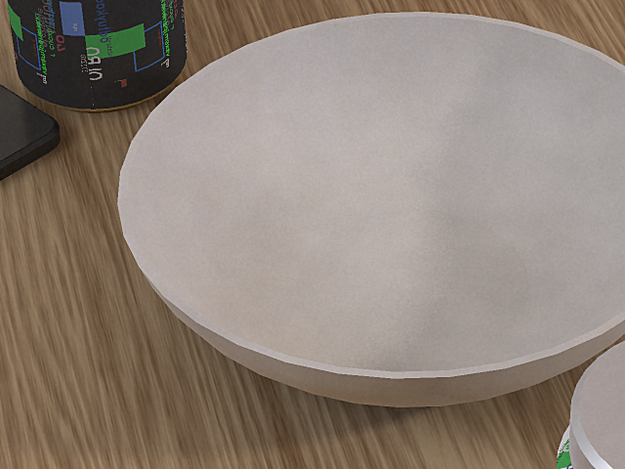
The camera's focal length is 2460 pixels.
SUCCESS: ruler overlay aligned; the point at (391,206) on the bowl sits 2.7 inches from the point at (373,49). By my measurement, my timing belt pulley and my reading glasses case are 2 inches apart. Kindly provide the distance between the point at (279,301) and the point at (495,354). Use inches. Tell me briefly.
3.5 inches

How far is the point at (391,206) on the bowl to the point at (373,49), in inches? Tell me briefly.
2.7 inches, going by the figure you gave.

